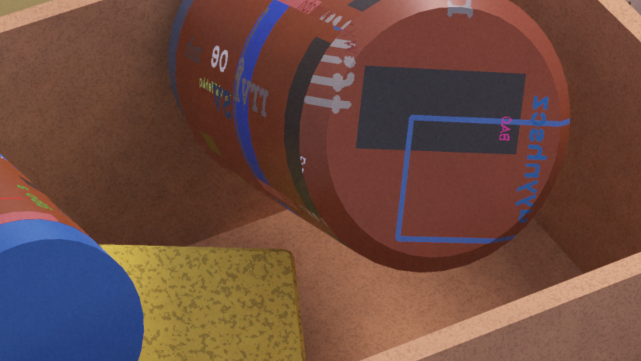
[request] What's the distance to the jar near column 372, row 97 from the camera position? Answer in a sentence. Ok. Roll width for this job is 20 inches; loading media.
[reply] The range from the camera to the jar near column 372, row 97 is 32 inches.
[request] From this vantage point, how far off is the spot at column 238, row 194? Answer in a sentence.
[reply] The distance from the camera to the spot at column 238, row 194 is 39 inches.
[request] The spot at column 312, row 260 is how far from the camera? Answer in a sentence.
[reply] Measured from the camera, the spot at column 312, row 260 is 39 inches away.
